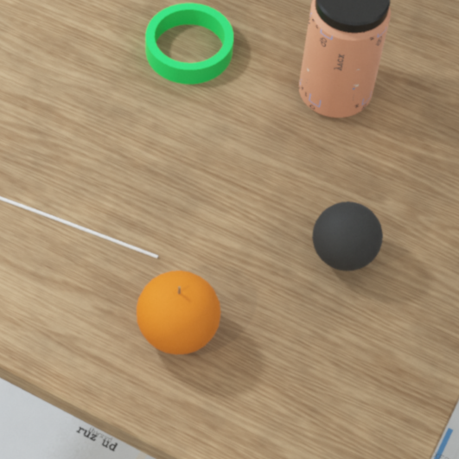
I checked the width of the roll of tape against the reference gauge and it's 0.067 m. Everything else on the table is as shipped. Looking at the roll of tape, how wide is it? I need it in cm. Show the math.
Physical span ≈ 6.7 cm (as stated)
No estimate is needed, so the answer is 6.7 cm.
